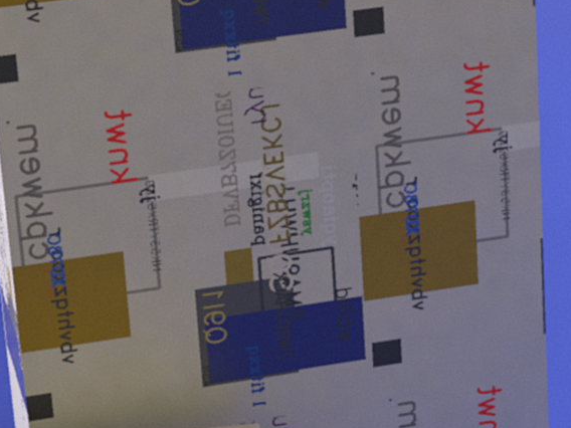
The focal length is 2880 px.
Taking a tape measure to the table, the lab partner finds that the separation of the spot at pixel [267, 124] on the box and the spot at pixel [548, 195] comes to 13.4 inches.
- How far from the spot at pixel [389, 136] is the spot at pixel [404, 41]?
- about 1.4 inches
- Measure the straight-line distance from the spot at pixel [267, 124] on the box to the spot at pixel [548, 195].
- 13.4 inches
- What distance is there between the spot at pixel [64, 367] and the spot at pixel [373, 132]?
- about 5.6 inches
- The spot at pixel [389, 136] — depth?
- about 41.7 inches
